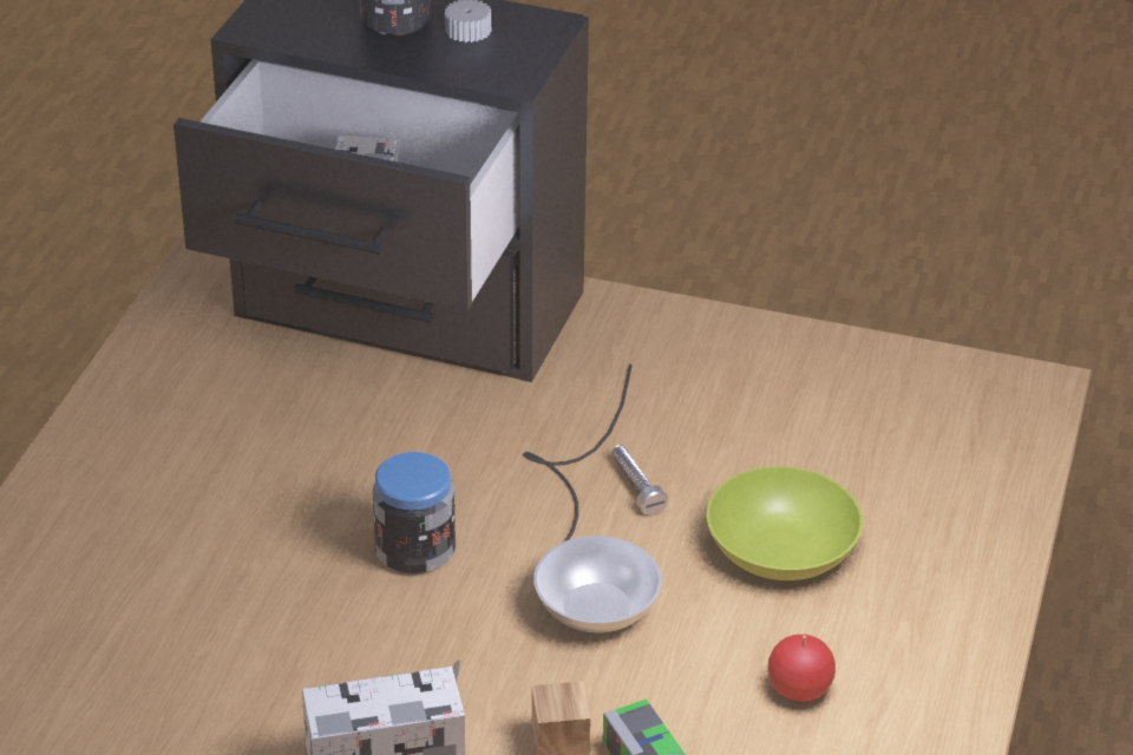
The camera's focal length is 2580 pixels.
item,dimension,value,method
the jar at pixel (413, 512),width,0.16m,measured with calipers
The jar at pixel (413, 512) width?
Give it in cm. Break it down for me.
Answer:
Actual size = 16.0 cm (as stated)
Answer: 16.0 cm
